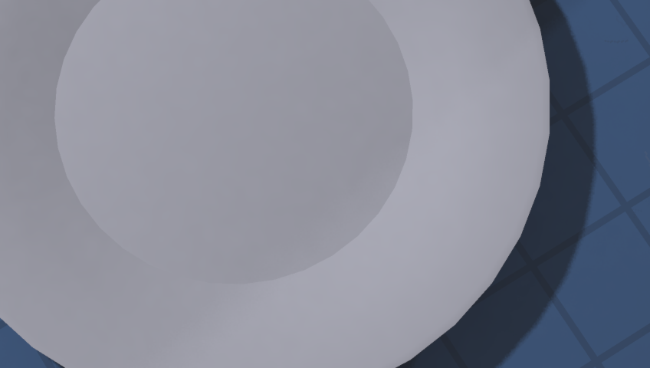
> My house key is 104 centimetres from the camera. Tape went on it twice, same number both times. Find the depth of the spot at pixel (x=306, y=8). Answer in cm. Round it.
Around 78 centimetres.
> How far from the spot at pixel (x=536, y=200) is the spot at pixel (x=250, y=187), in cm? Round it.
Estimated: 11 centimetres.
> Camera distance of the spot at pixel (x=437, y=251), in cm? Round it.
74 centimetres.
